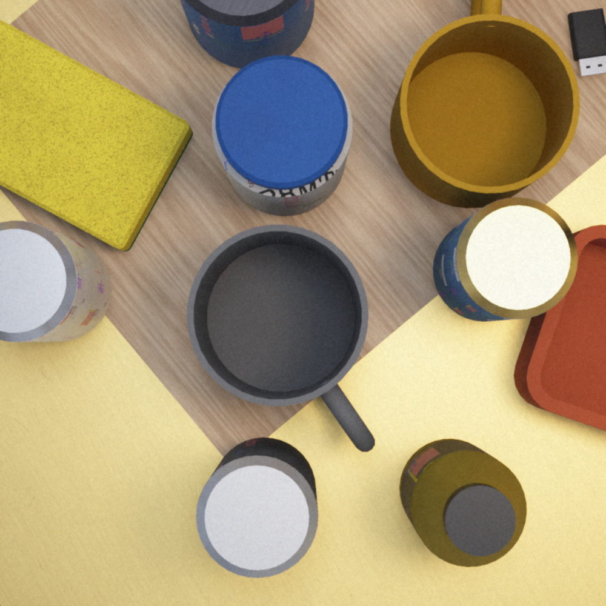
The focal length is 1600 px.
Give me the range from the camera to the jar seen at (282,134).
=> The depth is 68.7 cm.
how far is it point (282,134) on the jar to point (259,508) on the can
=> Around 16.1 cm, point to point.
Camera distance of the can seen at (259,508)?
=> I'd say 68.9 cm.
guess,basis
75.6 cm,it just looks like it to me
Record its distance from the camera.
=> Its depth is about 68.9 cm.
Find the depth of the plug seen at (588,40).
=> That's 81.8 cm.
